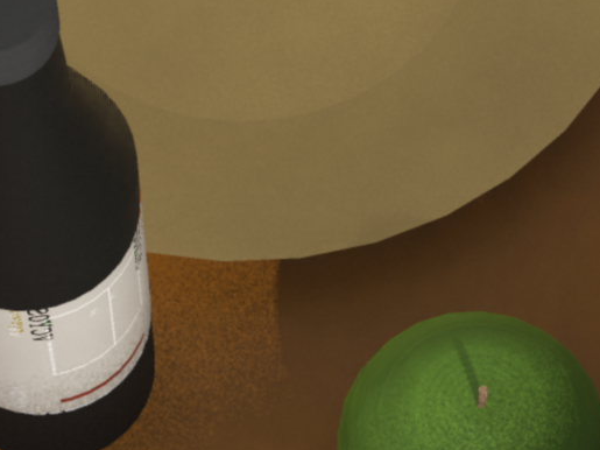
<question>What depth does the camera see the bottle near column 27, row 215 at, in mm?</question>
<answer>I'd say 767 millimeters.</answer>
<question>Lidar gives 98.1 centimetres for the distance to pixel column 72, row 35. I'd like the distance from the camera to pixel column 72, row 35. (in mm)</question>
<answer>981 millimeters, going by the figure you gave.</answer>
